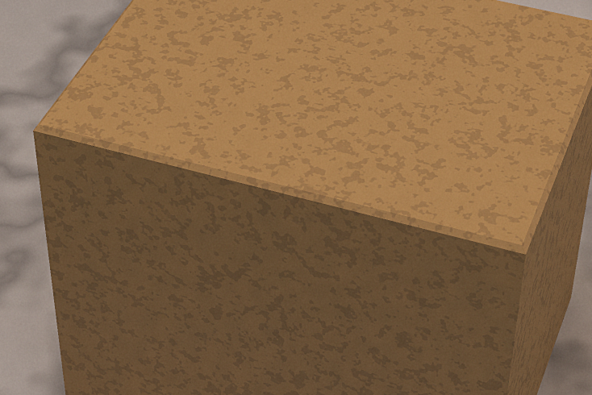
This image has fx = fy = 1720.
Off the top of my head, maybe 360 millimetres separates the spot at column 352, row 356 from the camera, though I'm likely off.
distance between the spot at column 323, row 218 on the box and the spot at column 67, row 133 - 41 millimetres
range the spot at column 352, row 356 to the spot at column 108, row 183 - 46 millimetres
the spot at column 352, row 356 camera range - 265 millimetres
